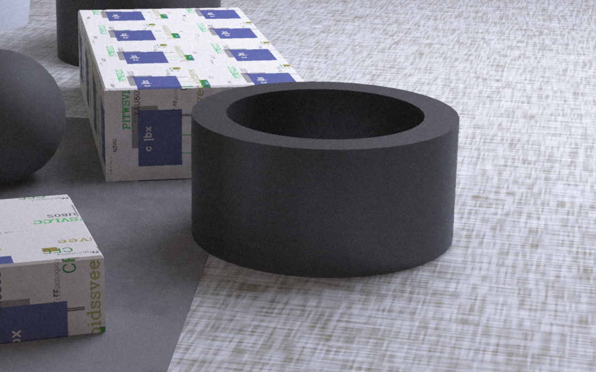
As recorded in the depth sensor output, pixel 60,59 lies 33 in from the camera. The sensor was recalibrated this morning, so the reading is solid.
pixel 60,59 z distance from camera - 33 in
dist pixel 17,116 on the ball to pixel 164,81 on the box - 2.7 in
